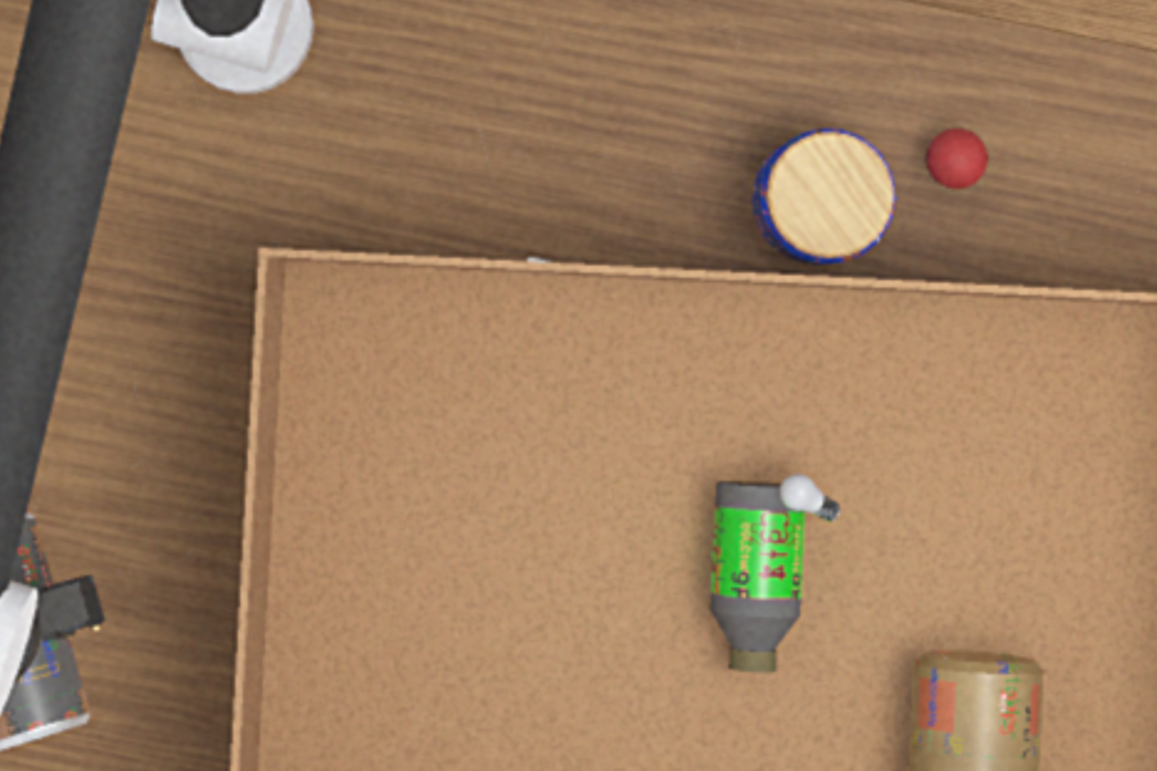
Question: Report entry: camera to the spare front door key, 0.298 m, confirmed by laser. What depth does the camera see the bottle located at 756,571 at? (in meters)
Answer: Roughly 2.02 m

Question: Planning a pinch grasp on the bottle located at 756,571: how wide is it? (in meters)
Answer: Roughly 0.06 m

